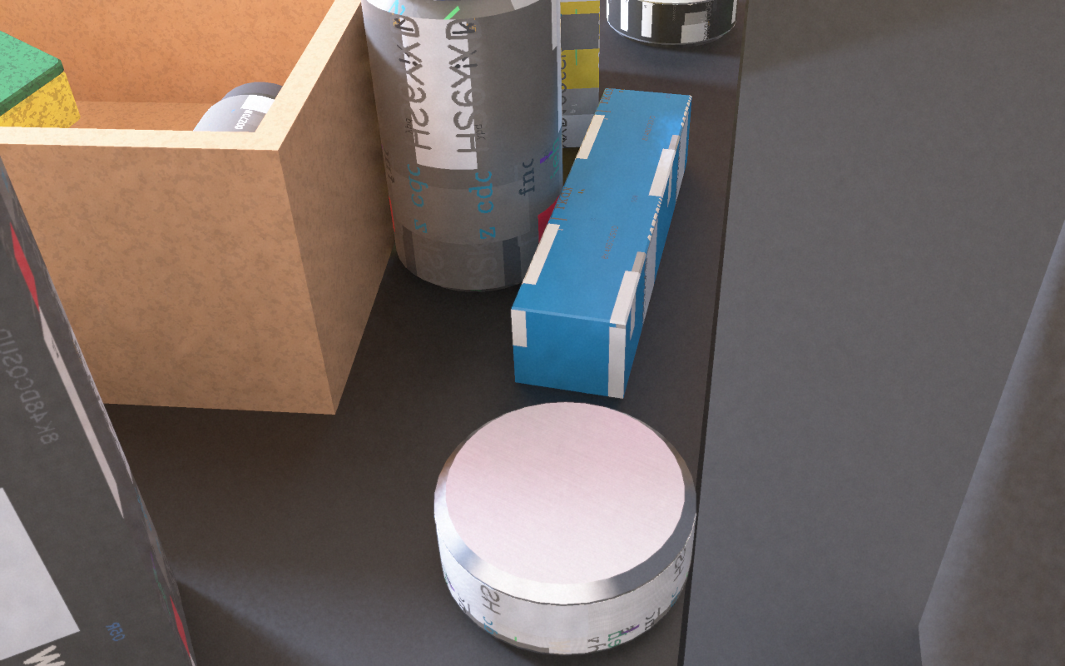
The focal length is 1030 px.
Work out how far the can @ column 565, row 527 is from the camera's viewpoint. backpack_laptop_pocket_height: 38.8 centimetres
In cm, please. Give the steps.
Physical size ≈ 8.0 cm
Edge pixels: (437, 529), (694, 529)
Apparent size = 694 − 437 = 257 px
Depth = focal length × physical size ÷ apparent size = 1030 × 8.0 ÷ 257 = 32.1 cm
